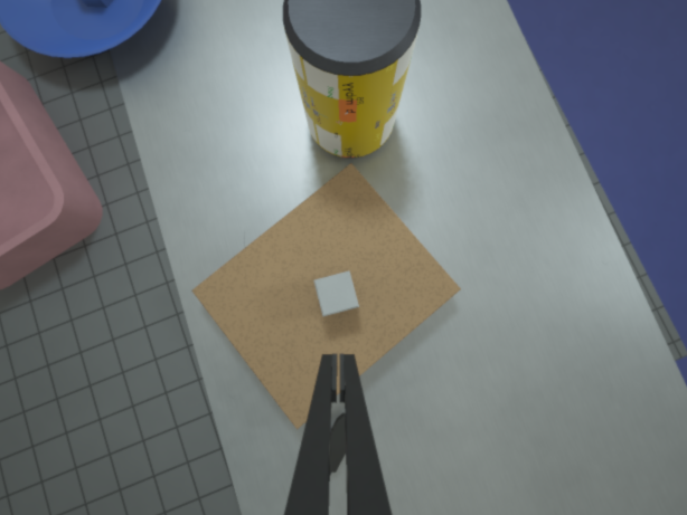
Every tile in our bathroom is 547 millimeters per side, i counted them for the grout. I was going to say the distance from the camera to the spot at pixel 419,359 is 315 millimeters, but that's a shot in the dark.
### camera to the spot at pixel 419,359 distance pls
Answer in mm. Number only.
251

